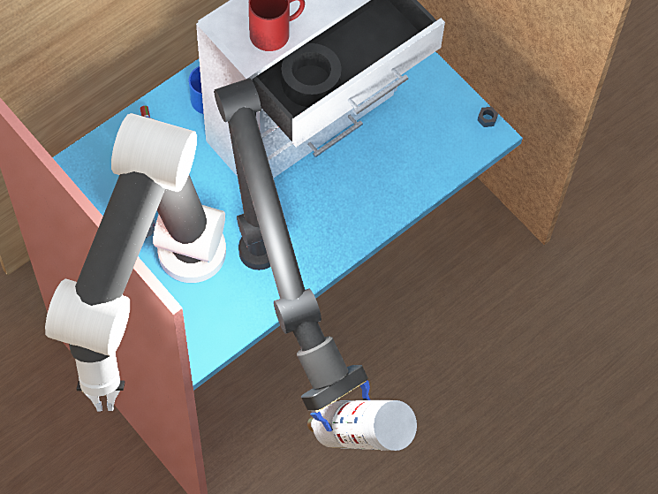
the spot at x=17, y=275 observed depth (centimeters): 421
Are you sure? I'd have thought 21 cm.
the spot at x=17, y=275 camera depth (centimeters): 421
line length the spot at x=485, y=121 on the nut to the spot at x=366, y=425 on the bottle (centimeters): 92
